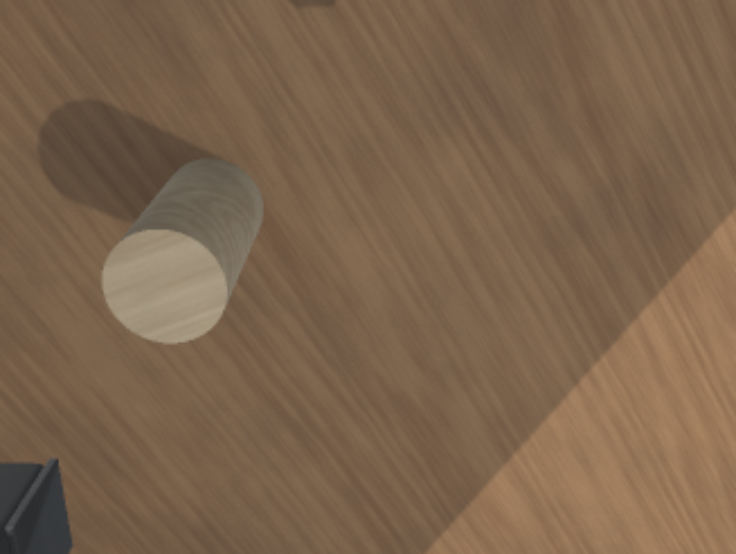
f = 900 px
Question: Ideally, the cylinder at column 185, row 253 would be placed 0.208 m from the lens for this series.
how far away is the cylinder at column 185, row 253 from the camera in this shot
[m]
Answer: About 0.25 m.

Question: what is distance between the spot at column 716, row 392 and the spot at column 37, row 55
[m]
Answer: About 0.272 m.

